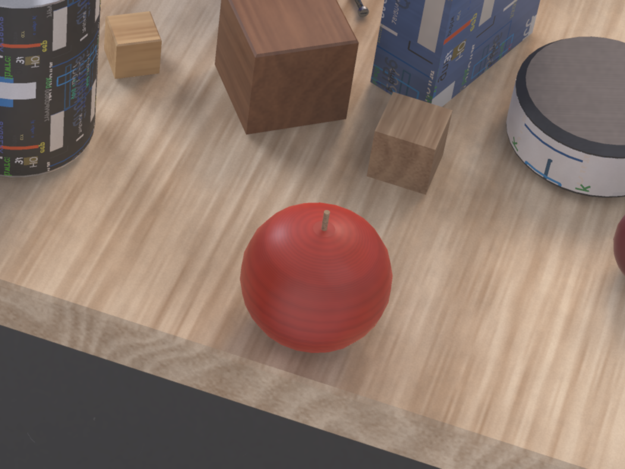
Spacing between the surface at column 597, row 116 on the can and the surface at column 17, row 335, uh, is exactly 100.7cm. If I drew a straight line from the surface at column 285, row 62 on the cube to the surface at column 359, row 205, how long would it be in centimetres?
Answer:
I get 7.5 cm.
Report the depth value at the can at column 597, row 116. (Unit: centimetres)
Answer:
It's 98.1 cm away.
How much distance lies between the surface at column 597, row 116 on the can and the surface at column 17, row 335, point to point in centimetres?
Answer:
I get 100.7 cm.
